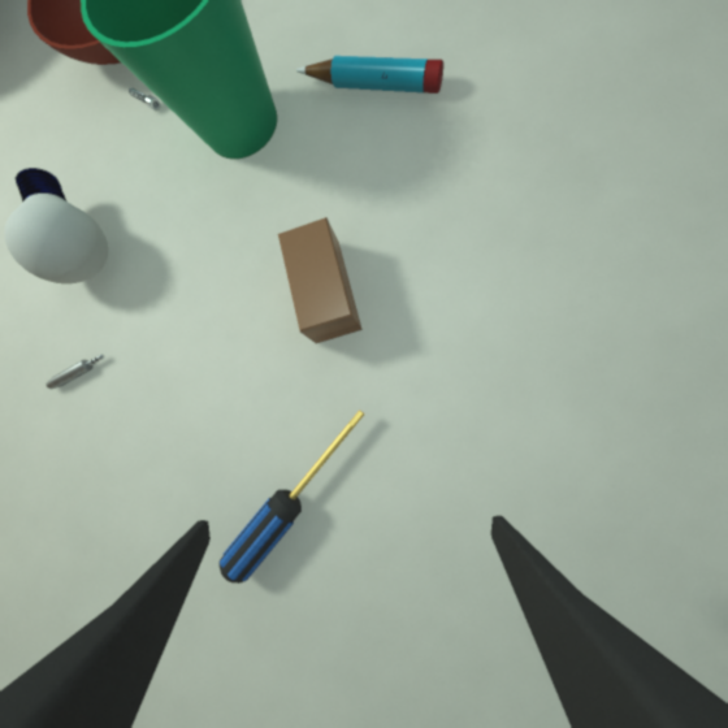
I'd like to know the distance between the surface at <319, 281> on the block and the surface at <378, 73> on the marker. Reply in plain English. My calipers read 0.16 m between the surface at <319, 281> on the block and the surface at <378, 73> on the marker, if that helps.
Straight line: 0.16 m.

